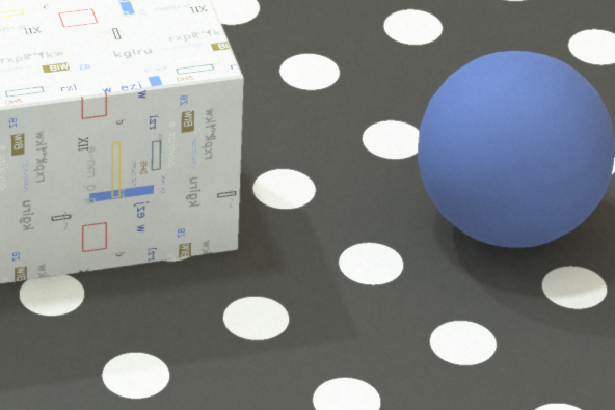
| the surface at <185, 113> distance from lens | 101.8 cm |
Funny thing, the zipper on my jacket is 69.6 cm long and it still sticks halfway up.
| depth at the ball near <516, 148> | 102.5 cm |
